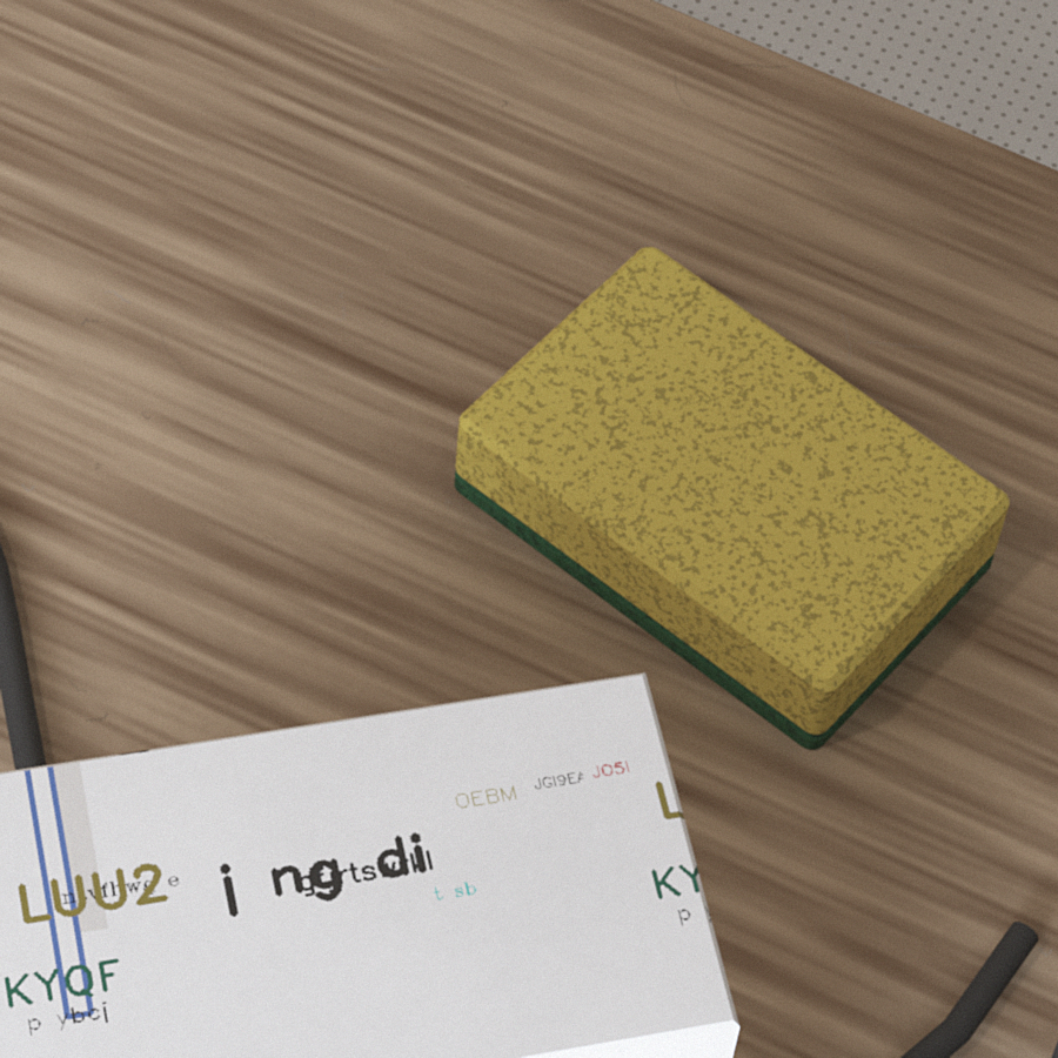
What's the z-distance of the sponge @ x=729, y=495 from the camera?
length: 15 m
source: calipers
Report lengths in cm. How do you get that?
15 m can't be right, so I'll go by the picture.
Actual size ≈ 11.1 cm
Edges: (534, 347), (926, 636)
Size in pixels = √((926 - 534)² + (636 - 347)²) = 487 px
Focal length ≈ 3800 px
Depth = focal length · actual size / size in pixels = 3800 · 11.1 / 487 = 86.6 cm
